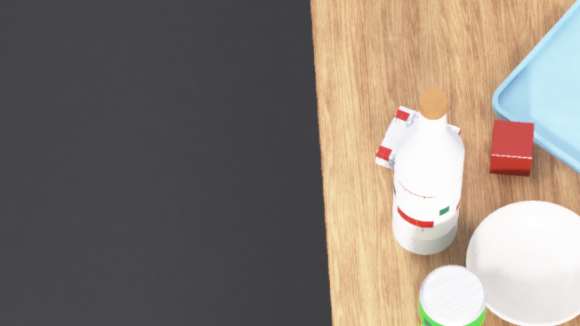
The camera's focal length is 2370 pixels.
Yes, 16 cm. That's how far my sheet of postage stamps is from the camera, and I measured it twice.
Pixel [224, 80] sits 394 cm from the camera.
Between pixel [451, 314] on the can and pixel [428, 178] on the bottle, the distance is 15 cm.
